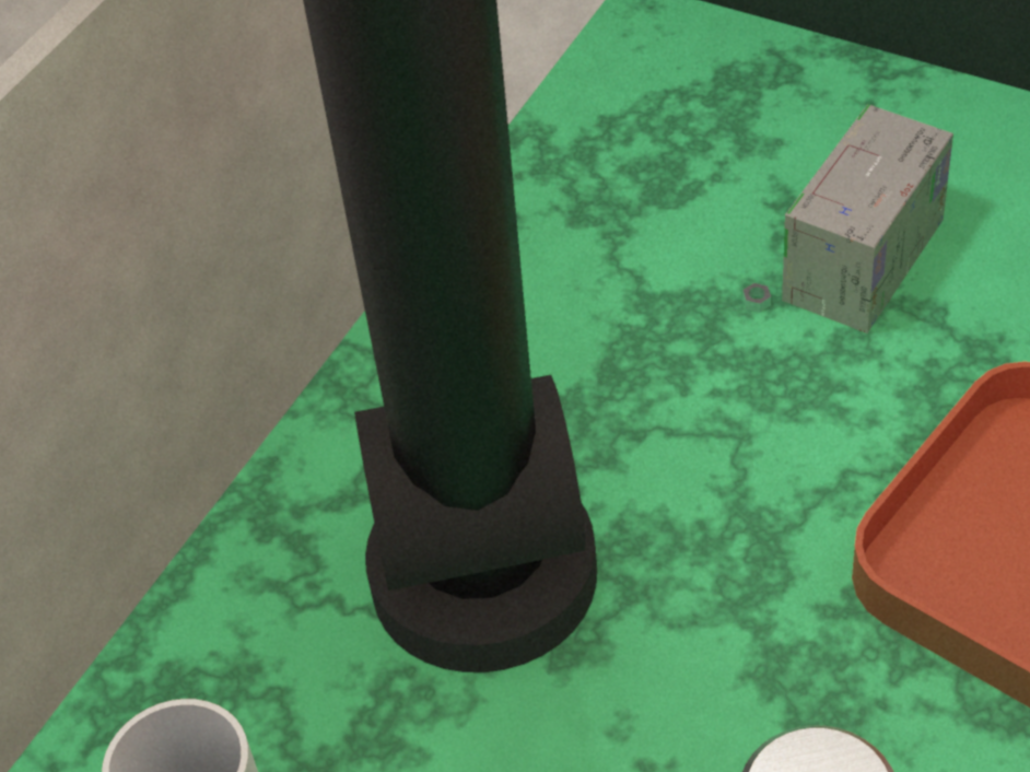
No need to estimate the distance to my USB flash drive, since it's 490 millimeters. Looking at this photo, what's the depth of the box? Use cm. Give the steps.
Physical span ≈ 13.8 cm
Edge pixels: (803, 307), (926, 125)
Span in the image = √((926 - 803)² + (307 - 125)²) = 220 px
Focal length ≈ 1960 px
Depth = focal length × physical span / span in the image = 1960 × 13.8 / 220 = 122.9 cm
